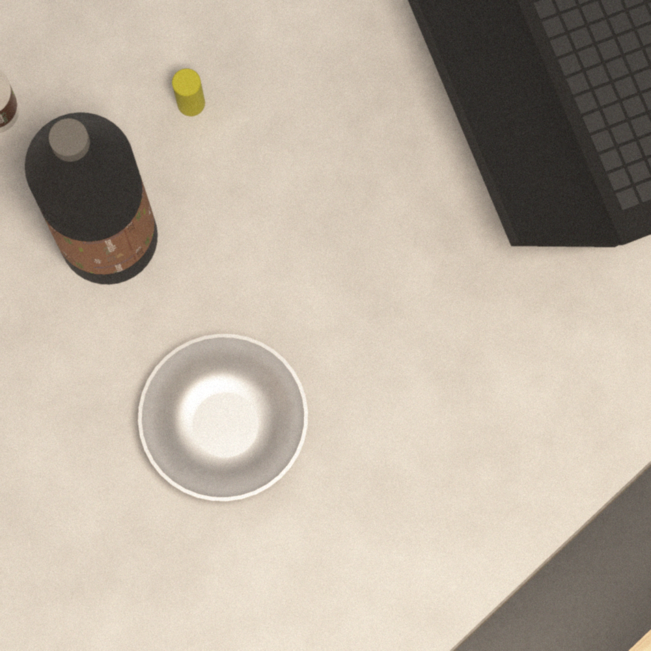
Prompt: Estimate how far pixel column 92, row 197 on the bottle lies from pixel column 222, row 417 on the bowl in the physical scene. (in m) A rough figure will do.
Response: 0.3 m.

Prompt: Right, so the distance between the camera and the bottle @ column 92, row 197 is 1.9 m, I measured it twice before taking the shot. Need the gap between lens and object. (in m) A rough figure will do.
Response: 1.9 m.

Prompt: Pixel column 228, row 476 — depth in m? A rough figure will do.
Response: 2.1 m.

